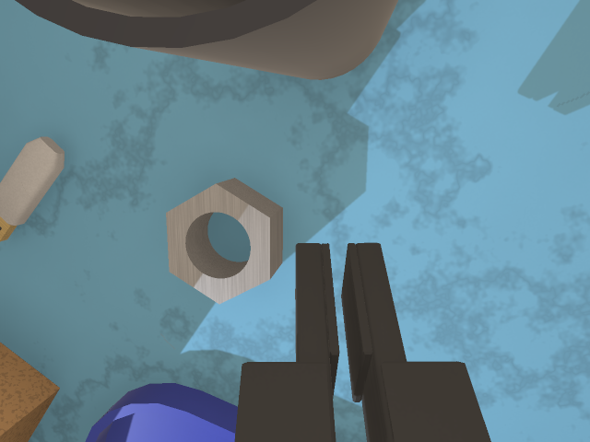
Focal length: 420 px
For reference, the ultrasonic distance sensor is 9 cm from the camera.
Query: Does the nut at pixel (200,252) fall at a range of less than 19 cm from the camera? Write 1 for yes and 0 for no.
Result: 1
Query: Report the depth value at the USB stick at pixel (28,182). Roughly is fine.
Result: That's 17 cm.
